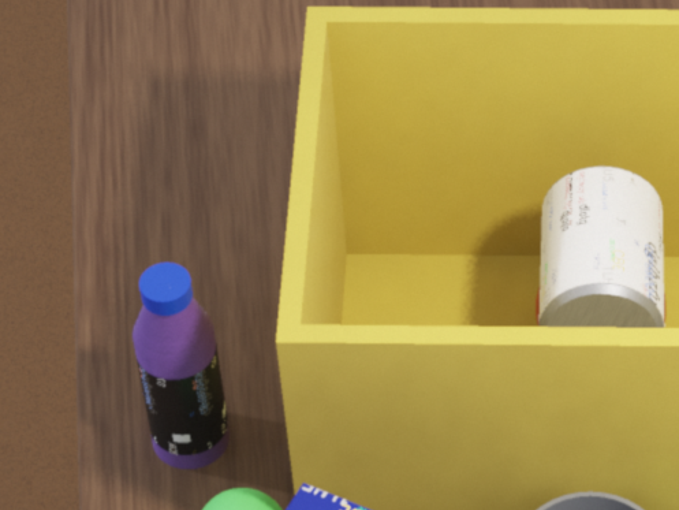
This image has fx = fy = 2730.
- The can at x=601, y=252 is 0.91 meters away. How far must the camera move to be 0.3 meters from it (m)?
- 0.61 meters.
